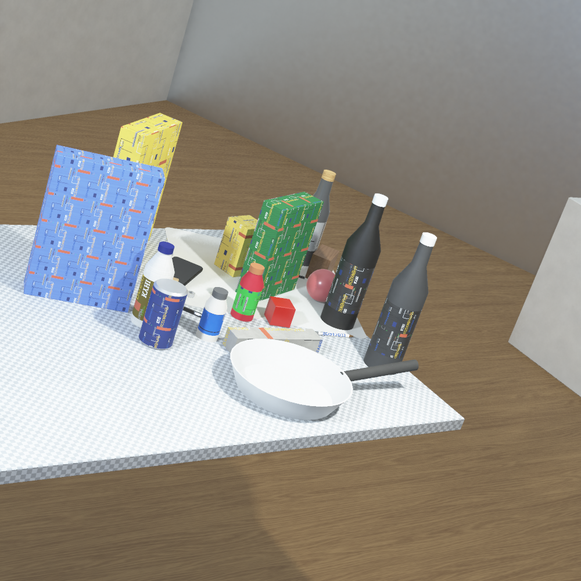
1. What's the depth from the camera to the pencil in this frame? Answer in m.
roughly 2.6 m
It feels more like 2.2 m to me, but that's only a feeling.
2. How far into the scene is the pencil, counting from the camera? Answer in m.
roughly 2.6 m
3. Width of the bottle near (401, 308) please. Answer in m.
roughly 0.07 m
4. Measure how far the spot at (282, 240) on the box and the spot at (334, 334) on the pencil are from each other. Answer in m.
roughly 0.23 m
